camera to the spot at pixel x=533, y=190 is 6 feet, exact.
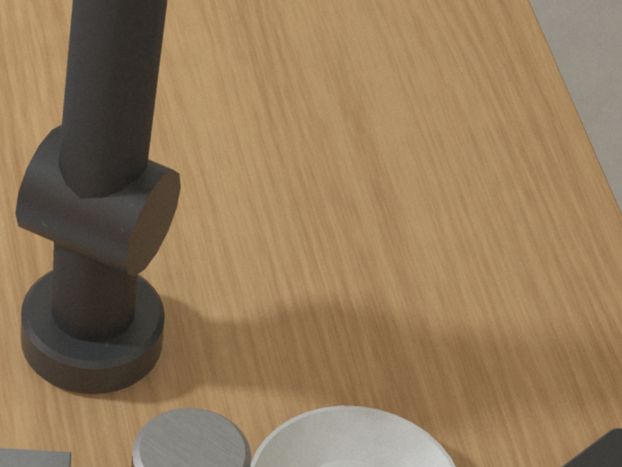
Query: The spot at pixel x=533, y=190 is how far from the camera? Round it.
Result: 6 feet
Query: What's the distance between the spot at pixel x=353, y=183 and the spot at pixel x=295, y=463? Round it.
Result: roughly 1 foot
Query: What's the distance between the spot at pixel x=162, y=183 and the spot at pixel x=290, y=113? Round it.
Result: roughly 1 foot
